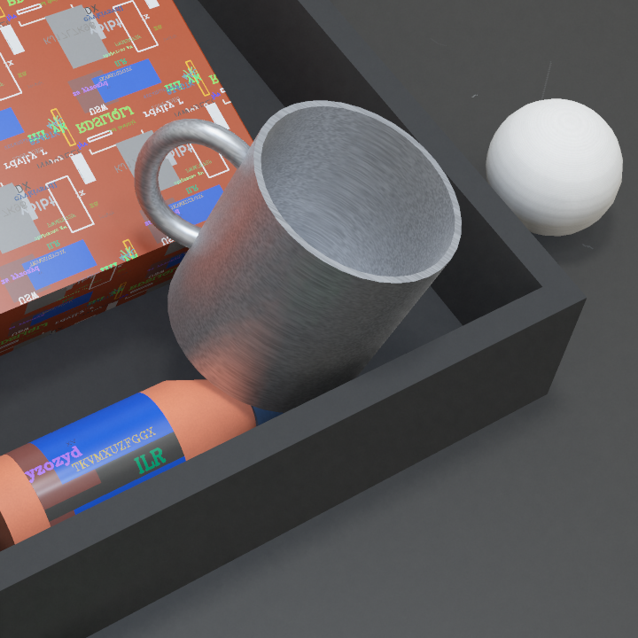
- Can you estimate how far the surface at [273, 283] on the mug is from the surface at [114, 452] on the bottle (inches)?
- around 3.7 inches
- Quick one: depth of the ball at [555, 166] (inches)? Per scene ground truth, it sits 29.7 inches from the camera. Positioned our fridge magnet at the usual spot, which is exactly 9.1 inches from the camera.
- 29.7 inches
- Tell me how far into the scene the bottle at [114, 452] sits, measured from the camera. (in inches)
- around 25 inches
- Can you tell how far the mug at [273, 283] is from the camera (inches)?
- around 24.1 inches
